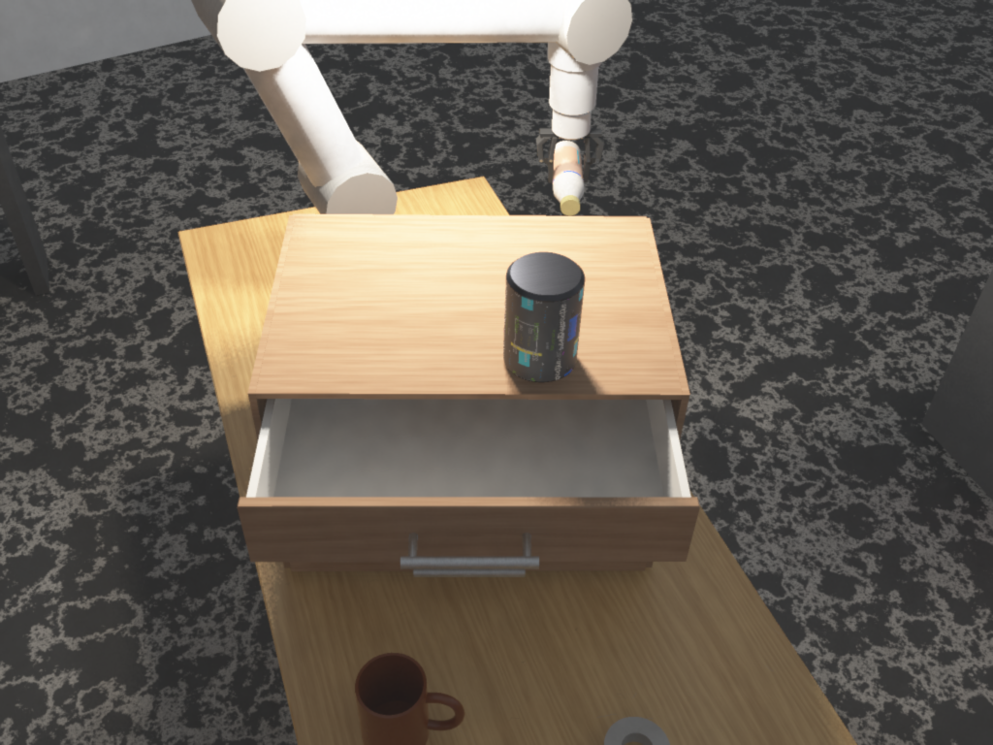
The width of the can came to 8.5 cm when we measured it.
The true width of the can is 8.5 cm.
